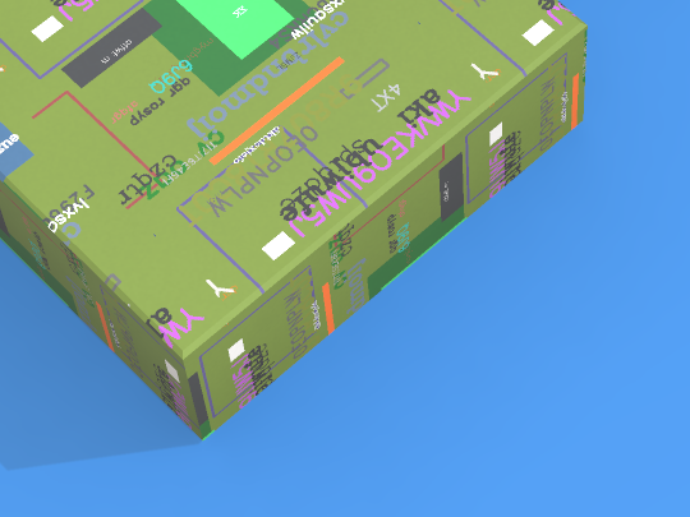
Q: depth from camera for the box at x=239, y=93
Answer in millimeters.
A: 406 mm
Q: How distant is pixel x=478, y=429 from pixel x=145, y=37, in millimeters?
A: 81 mm
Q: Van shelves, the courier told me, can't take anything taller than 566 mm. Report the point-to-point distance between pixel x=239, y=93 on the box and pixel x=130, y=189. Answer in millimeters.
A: 23 mm
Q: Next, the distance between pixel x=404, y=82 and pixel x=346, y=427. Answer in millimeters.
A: 55 mm
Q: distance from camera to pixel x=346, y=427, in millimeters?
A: 411 mm
